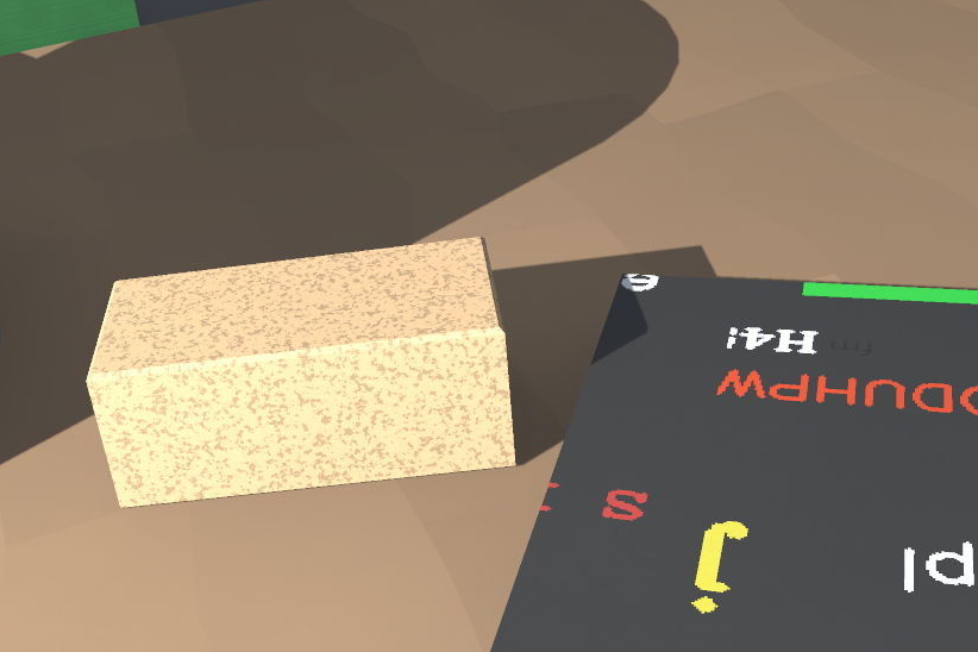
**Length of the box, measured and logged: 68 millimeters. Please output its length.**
68 millimeters

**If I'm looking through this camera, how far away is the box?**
221 millimeters

